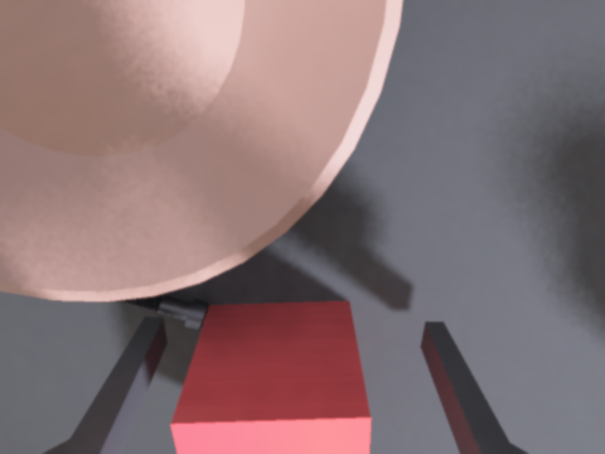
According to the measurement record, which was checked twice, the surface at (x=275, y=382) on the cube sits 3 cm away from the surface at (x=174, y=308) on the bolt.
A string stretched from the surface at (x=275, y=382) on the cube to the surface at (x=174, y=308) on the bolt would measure 3 cm.
